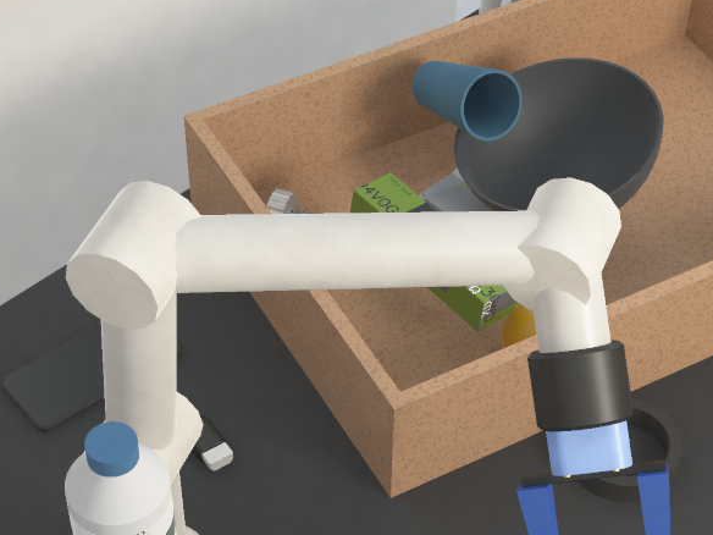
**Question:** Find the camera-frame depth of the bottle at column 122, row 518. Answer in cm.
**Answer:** The scene depth at the bottle at column 122, row 518 is 100.3 cm.

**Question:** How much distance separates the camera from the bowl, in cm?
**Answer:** The bowl is at a depth of 172.4 cm.

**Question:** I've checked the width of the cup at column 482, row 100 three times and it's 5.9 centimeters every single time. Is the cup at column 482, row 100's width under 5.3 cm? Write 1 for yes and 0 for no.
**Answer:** 0

